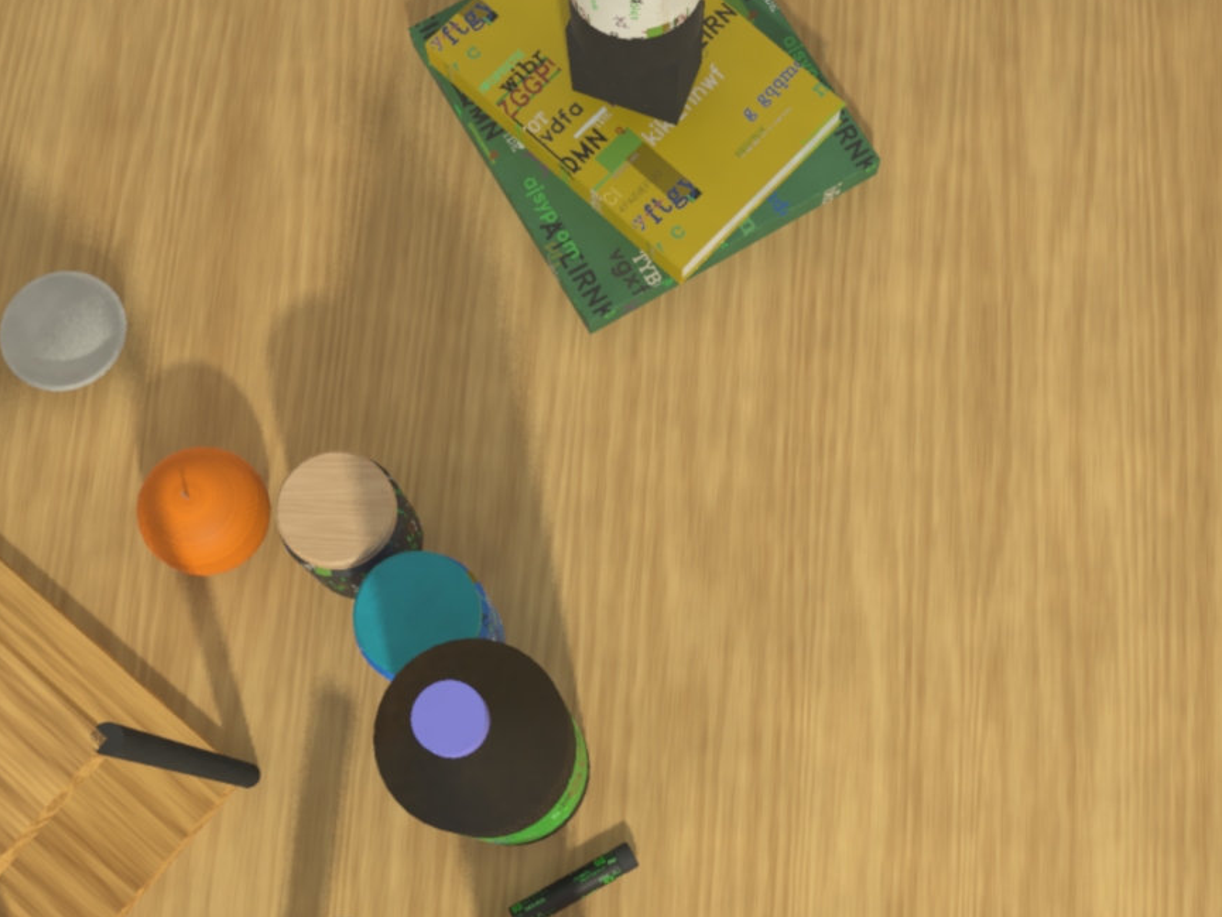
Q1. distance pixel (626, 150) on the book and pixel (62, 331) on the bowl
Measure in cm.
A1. approximately 36.9 centimetres

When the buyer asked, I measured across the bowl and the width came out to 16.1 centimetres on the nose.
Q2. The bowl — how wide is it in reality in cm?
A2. 16.1 centimetres

